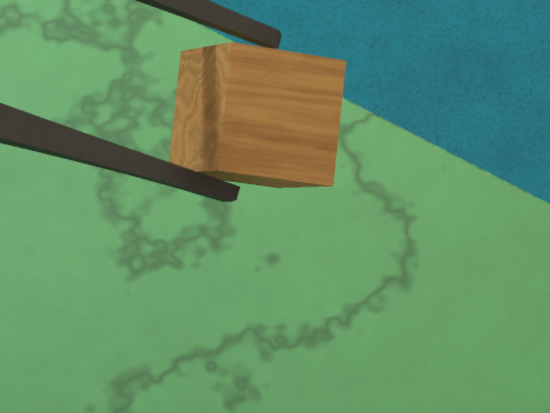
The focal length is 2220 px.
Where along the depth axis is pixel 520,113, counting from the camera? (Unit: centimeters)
176.2
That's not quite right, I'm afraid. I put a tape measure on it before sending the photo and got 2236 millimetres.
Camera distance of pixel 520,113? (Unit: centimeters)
223.6
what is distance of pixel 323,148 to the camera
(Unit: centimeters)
78
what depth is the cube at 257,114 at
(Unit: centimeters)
76.9
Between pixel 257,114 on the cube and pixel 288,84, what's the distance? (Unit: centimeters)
1.6
